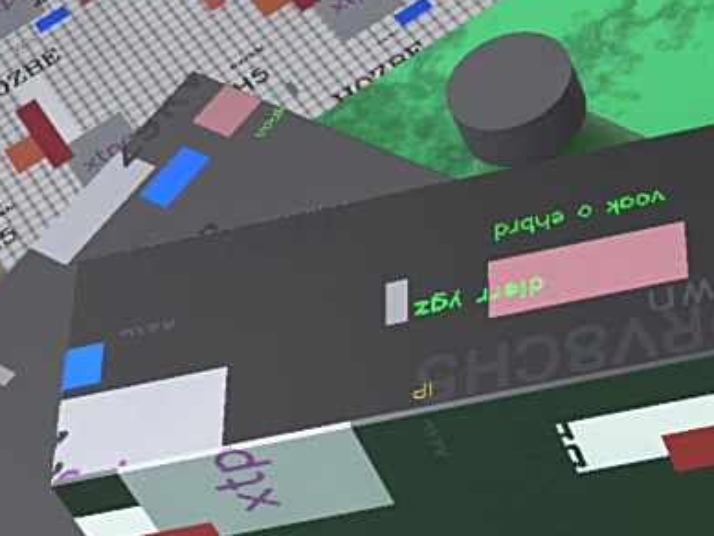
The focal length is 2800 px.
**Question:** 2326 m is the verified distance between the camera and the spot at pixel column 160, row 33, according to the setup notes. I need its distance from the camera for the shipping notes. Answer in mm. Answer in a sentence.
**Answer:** 2326 m can't be right. It looks like about 2326 millimeters.

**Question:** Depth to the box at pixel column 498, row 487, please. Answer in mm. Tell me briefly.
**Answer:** Roughly 573 millimeters.

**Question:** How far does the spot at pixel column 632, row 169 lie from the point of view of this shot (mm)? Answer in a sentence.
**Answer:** The camera is 575 millimeters from the spot at pixel column 632, row 169.

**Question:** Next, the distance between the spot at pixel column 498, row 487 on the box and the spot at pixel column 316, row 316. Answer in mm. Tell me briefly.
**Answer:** Looks like 51 millimeters.

